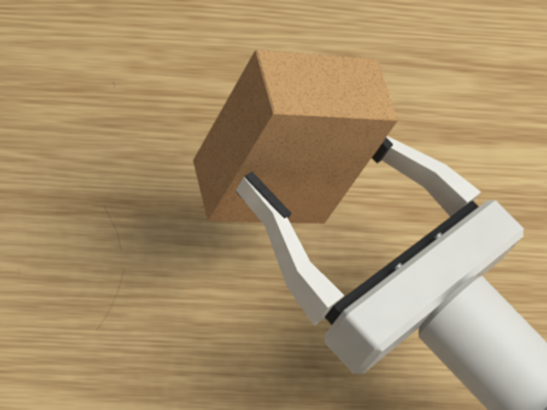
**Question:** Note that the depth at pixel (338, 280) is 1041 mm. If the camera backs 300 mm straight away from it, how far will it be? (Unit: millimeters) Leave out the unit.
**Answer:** 1341

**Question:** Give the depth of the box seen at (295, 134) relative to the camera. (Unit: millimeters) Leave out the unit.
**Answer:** 884

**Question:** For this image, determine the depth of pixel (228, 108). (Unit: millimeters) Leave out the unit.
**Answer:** 918

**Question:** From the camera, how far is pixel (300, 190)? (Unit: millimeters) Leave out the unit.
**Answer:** 937

